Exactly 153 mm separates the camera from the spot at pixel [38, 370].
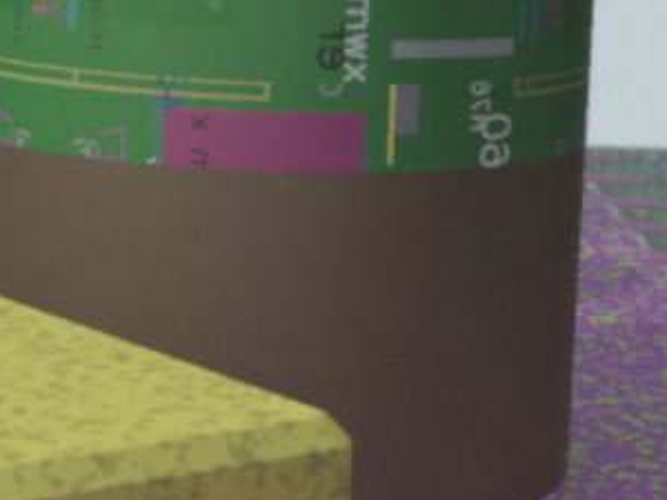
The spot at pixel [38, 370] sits 153 mm from the camera.
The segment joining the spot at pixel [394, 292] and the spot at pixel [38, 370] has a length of 55 mm.
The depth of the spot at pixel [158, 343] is 203 mm.
